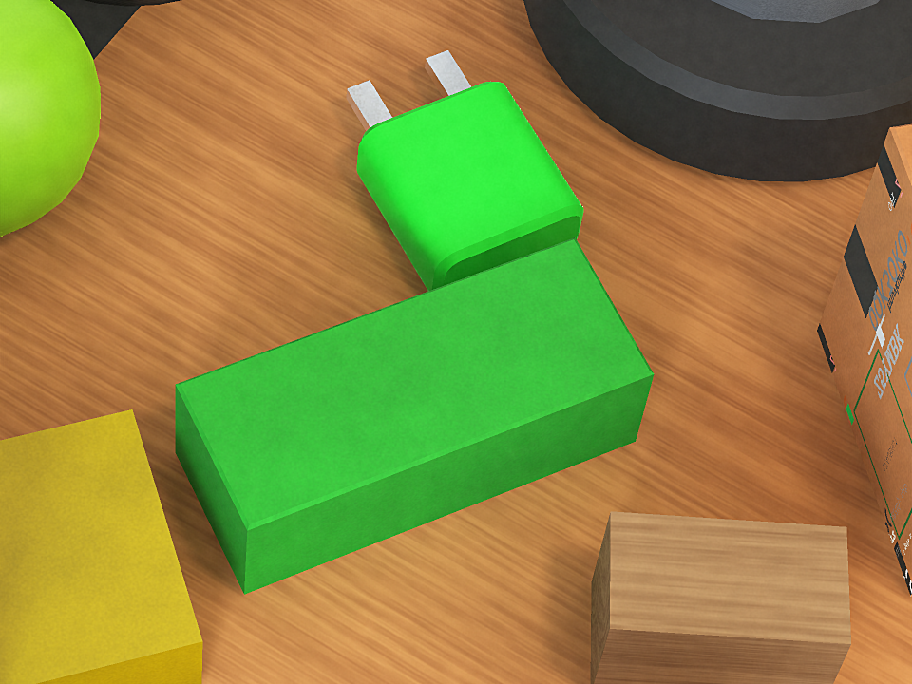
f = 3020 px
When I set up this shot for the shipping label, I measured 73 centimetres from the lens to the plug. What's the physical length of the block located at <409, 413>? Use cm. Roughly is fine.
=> 11 centimetres
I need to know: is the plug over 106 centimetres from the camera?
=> No
